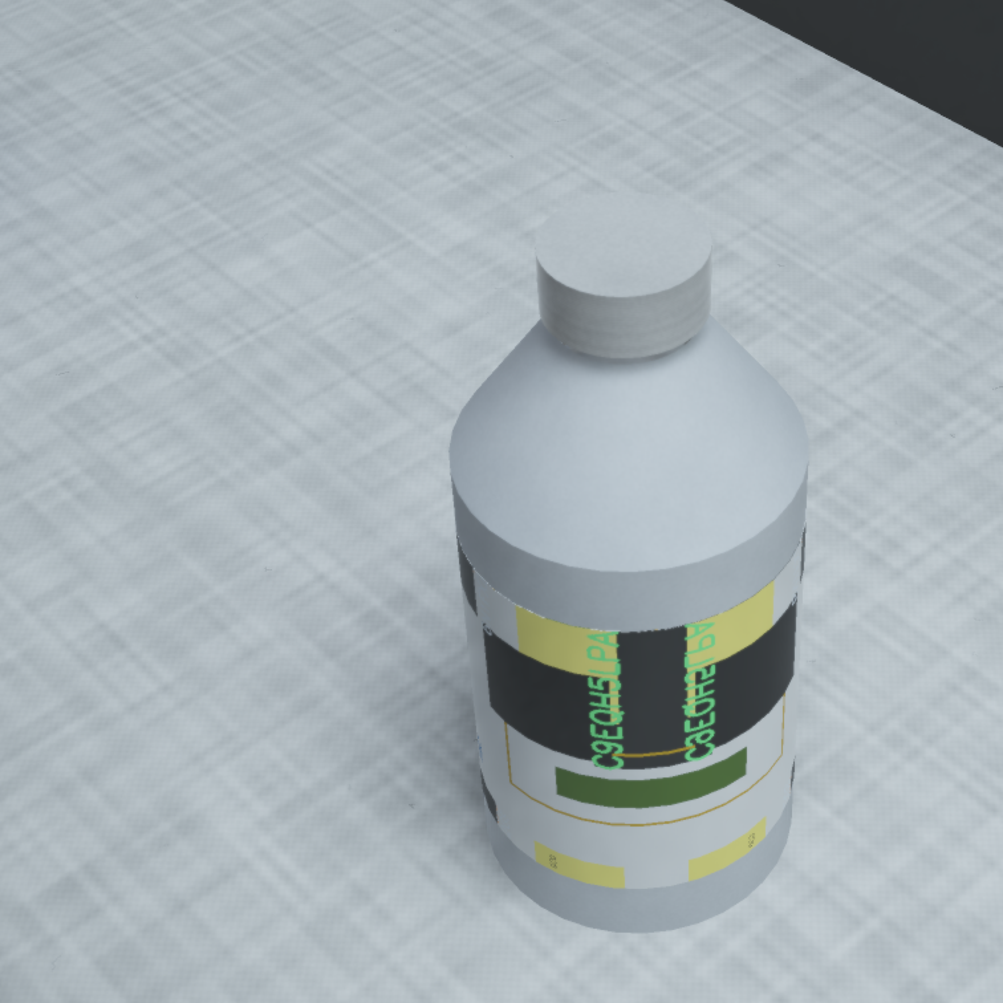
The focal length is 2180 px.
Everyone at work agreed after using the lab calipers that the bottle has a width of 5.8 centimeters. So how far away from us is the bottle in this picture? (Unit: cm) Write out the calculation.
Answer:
Actual size ≈ 5.8 cm, as given
Endpoints: (459, 563), (803, 563)
Size in pixels = 803 - 459 = 344 px
Distance from the camera = focal length · actual size / size in pixels = 2180 · 5.8 / 344 = 36.8 cm
